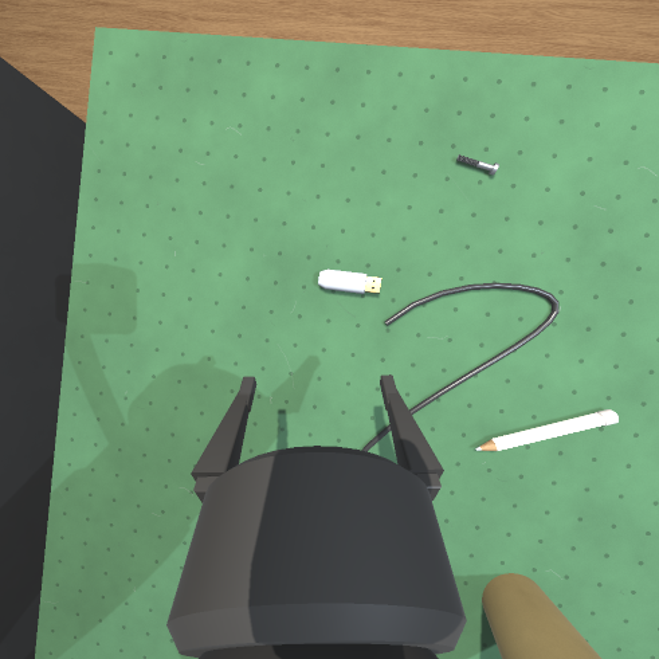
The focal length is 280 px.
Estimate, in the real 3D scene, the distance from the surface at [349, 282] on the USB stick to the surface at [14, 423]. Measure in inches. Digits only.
19.3
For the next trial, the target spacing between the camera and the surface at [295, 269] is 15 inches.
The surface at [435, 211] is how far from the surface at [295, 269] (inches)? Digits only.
4.7
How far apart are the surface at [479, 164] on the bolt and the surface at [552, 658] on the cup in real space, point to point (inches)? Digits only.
12.8
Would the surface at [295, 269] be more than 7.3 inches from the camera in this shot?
Yes.
